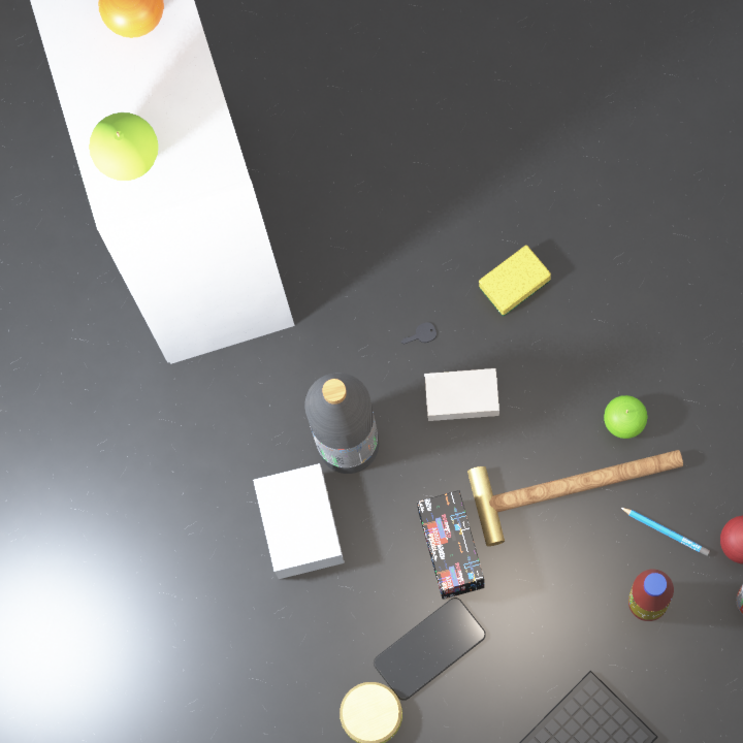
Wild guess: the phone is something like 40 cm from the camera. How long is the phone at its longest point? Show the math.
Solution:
Depth: about 325.0 cm
Opposite edges: (387, 681), (471, 615)
Span in pixels = sqrt((471 - 387)^2 + (681 - 615)^2) = 107 px
Focal length: about 2340 px
Physical span = depth * span in pixels / focal length = 325.0 * 107 / 2340 = 14.9 cm
